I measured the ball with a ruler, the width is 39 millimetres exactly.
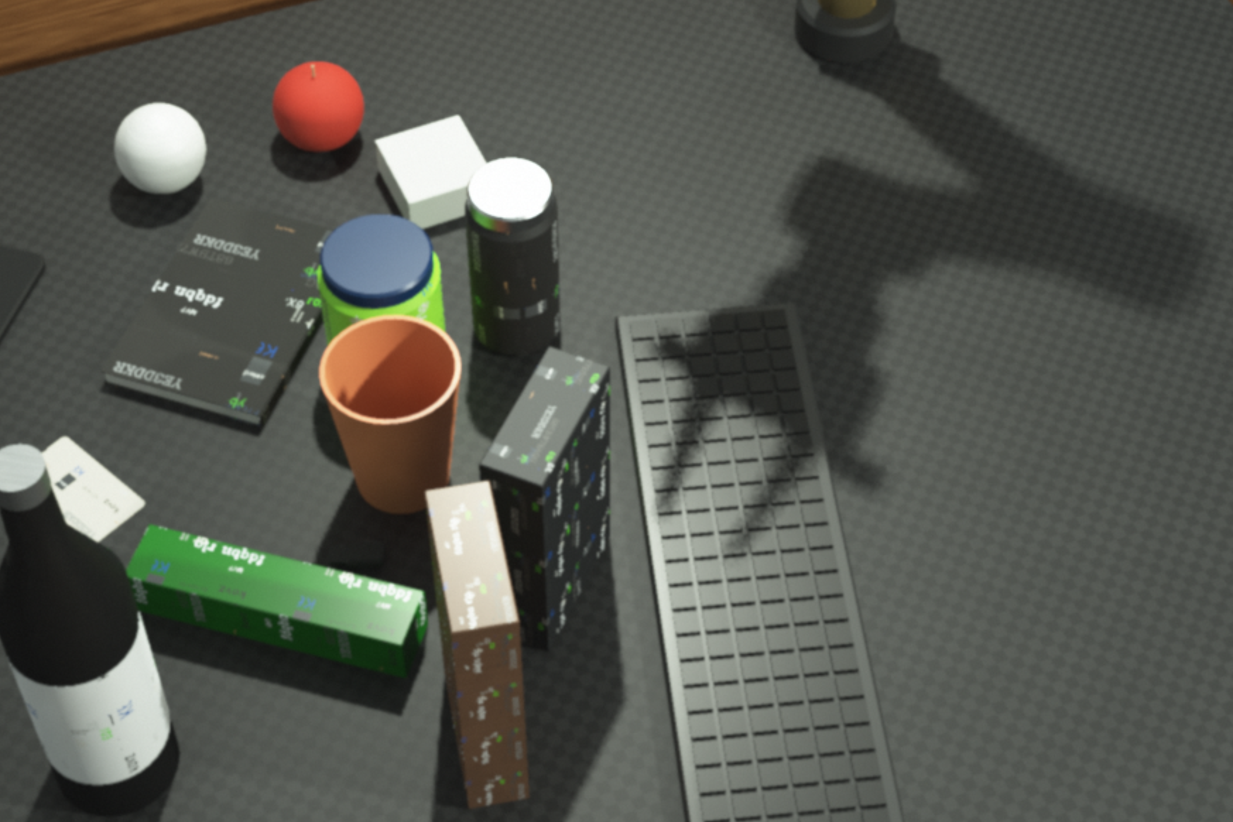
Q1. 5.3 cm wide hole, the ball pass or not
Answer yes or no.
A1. yes

